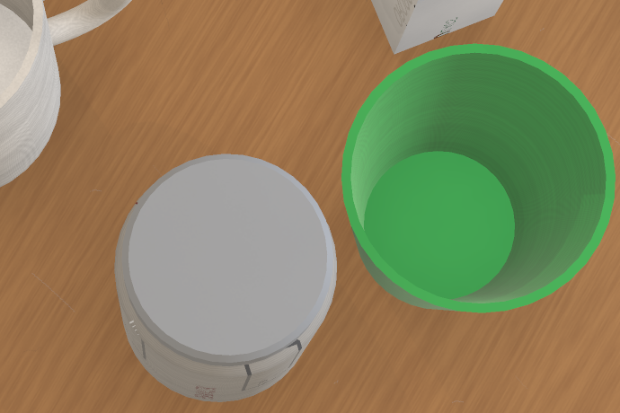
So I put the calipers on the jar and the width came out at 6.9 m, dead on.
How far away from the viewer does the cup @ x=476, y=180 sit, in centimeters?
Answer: 66.7 centimeters
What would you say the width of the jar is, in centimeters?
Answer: I think there's been a mix-up: it looks like 6.9 centimeters, not 6.9 m.
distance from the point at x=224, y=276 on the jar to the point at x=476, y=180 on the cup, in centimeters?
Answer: 15.6 centimeters
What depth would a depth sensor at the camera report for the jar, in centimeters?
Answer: 55 centimeters
